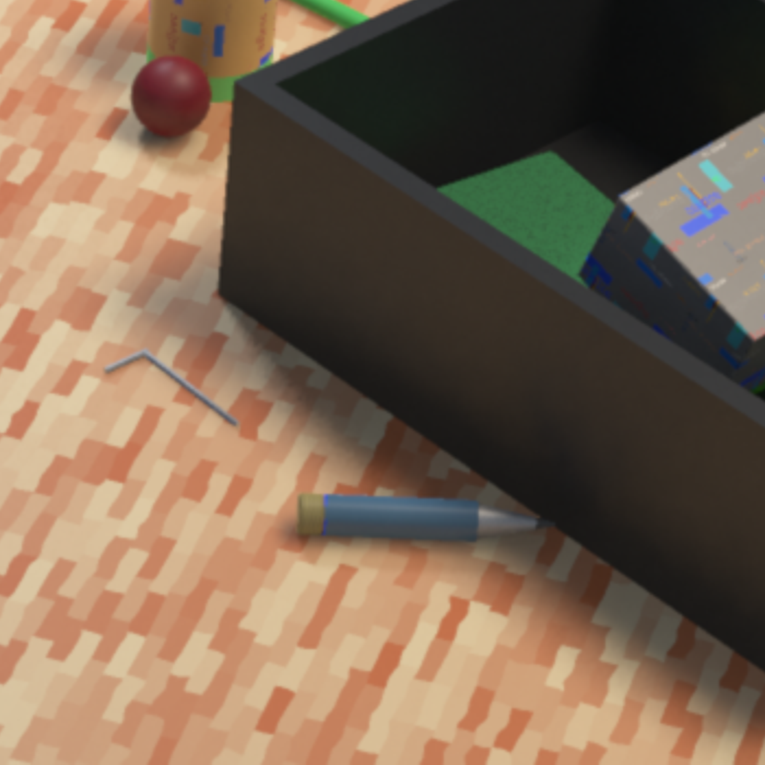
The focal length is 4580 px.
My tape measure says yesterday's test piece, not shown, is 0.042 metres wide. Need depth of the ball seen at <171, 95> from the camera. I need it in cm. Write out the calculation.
Physical size ≈ 3.8 cm
Endpoints: (132, 96), (210, 96)
Size in pixels = 210 - 132 = 78 px
Distance from the camera = focal length × physical size / size in pixels = 4580 × 3.8 / 78 = 223.1 cm
